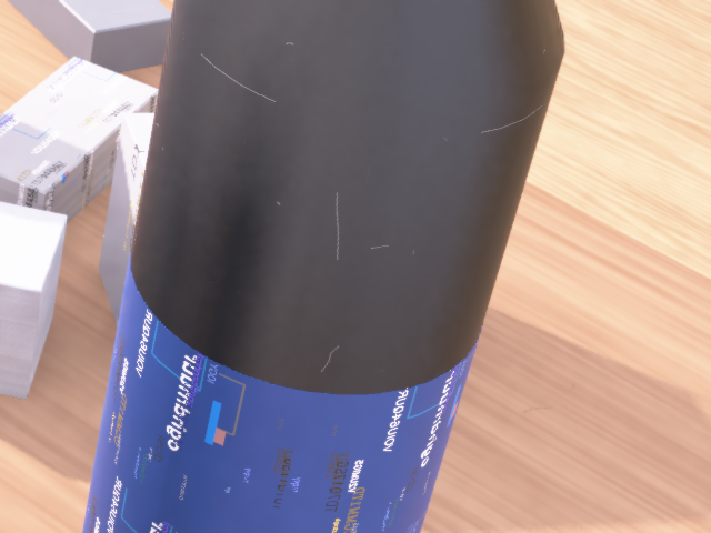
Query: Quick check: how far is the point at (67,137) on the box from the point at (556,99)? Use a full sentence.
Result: Between the point at (67,137) on the box and the point at (556,99), the distance is 79.8 inches.
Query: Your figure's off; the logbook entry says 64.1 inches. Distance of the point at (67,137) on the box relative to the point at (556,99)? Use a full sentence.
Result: Between the point at (67,137) on the box and the point at (556,99), the distance is 64.1 inches.
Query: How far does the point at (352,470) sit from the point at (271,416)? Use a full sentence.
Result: Between the point at (271,416) and the point at (352,470), the distance is 0.8 inches.
